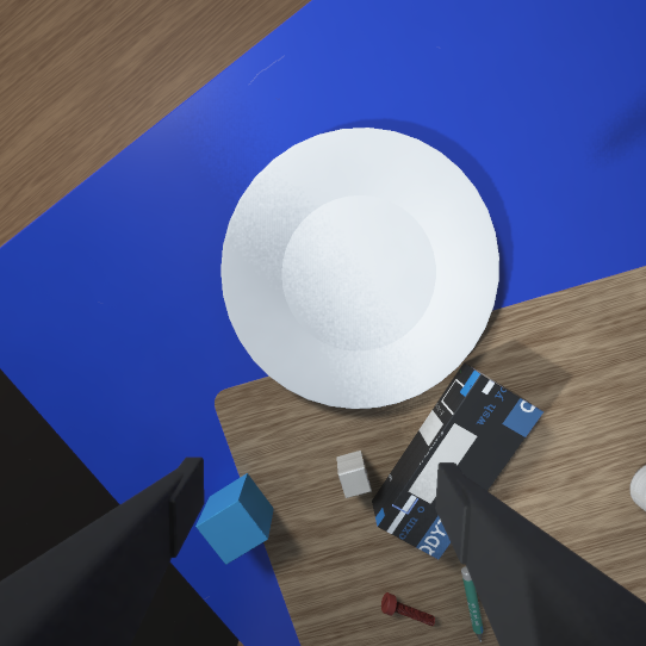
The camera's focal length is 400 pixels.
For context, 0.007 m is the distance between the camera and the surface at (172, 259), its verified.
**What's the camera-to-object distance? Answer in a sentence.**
That 0.007 m doesn't fit this picture. I'd estimate 0.367 m.

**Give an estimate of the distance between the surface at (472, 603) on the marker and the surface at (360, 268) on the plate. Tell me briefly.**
Close to 0.369 m.

